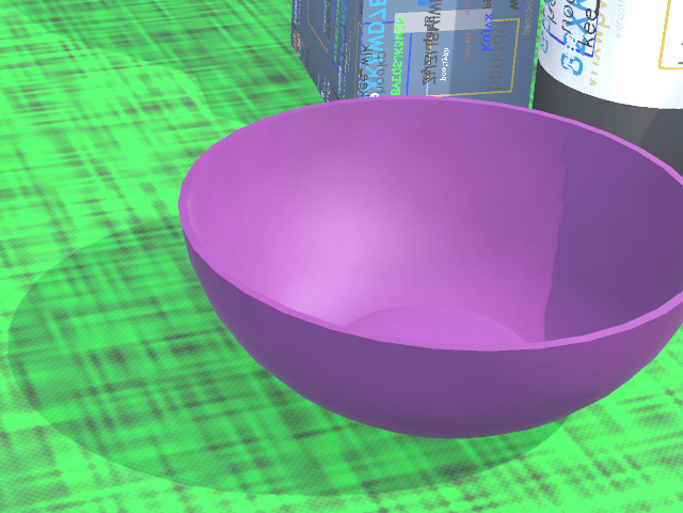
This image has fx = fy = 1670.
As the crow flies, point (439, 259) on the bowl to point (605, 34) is 11.7 cm.
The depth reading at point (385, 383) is 45.9 cm.
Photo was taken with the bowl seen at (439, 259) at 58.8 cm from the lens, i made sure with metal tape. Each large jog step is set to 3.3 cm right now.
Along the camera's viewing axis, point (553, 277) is 57.4 cm out.
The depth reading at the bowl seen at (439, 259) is 58.8 cm.
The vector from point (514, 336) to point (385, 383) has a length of 11.1 cm.
